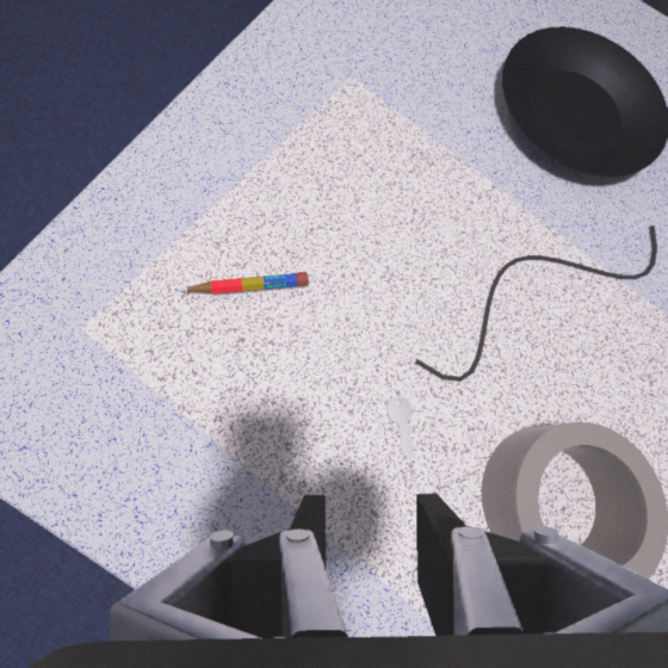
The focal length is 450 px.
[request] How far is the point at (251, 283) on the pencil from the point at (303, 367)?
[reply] Around 2.9 in.
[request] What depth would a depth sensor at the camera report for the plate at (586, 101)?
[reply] Around 17.4 in.
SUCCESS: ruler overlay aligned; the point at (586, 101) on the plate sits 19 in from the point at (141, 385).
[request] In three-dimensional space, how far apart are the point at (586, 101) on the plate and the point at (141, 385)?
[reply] 19 in.
